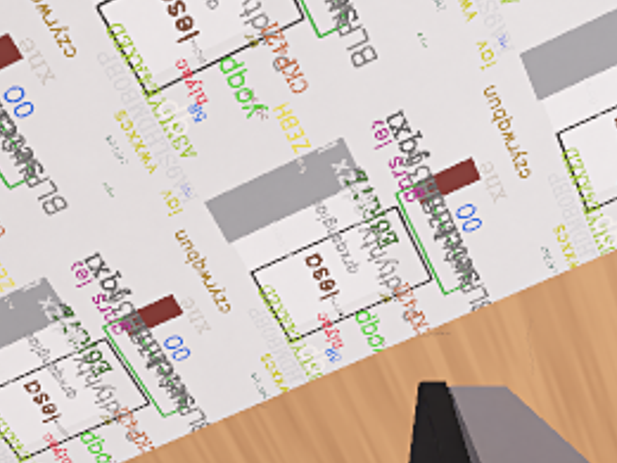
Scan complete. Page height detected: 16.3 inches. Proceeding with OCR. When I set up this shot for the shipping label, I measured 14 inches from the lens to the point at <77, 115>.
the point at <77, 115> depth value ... 14 inches
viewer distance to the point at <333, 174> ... 14.8 inches
